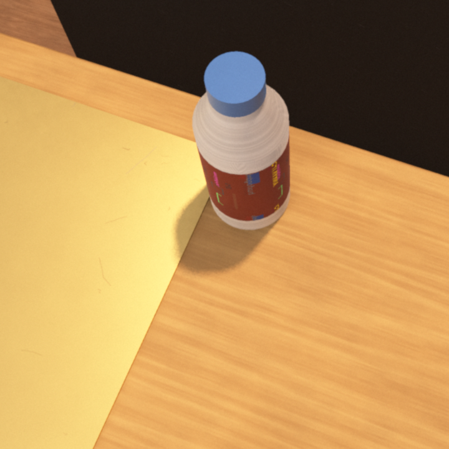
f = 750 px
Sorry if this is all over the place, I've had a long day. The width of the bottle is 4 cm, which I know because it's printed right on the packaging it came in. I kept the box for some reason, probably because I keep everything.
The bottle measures 4 cm across.
